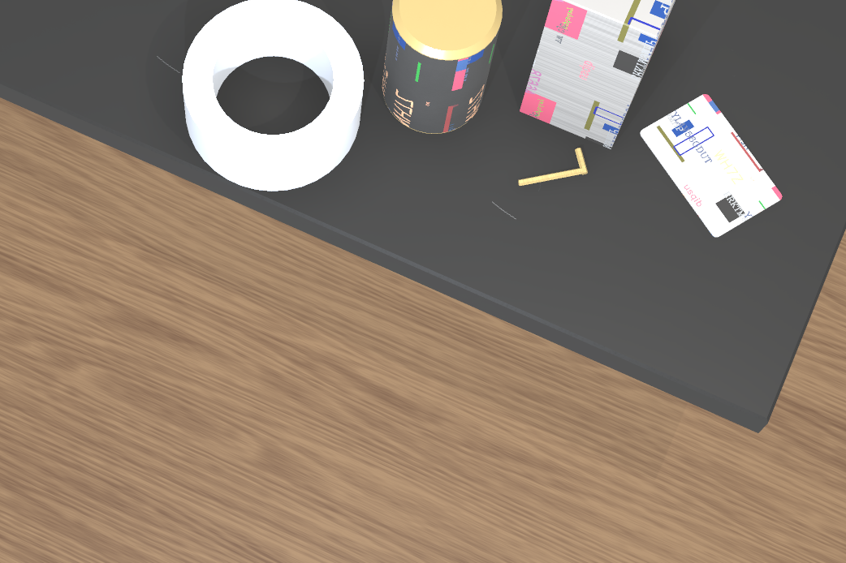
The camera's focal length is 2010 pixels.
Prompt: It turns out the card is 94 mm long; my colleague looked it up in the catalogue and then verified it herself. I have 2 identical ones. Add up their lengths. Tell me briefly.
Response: That would be 188 mm.

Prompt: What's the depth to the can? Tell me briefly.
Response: 1324 mm from the camera.

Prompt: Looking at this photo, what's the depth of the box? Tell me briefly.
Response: Depth: 1283 mm.

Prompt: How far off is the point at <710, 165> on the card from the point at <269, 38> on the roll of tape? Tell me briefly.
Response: I get 329 mm.

